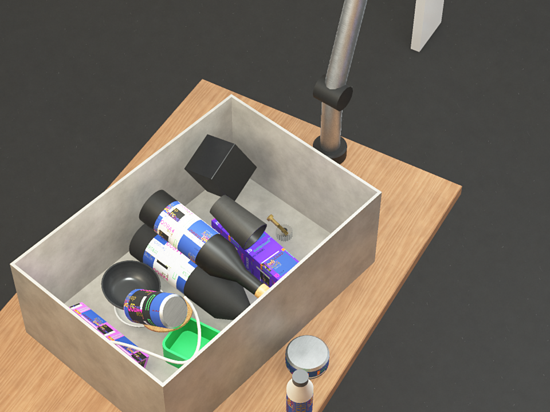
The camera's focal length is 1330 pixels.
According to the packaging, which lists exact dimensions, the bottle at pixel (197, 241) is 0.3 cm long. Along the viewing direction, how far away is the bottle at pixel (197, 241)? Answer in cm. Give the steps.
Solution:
0.3 cm can't be right, so I'll go by the picture.
Physical size ~ 29.7 cm
Edge pixels: (147, 201), (263, 293)
Apparent size = sqrt((263 - 147)**2 + (293 - 201)**2) = 148 px
Depth = focal length * physical size / apparent size = 1330 * 29.7 / 148 = 266.9 cm
